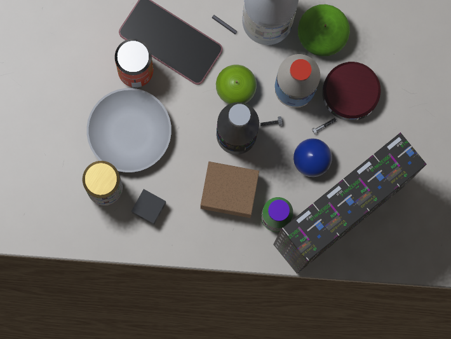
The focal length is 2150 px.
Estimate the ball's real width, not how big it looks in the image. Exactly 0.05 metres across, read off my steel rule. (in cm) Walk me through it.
True span = 5.0 cm (as stated)
So the width is 5.0 cm.
